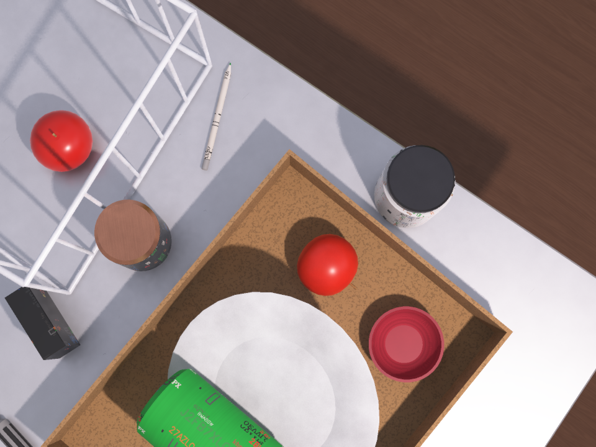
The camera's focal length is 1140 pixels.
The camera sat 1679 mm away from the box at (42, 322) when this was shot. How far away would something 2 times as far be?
3358 mm

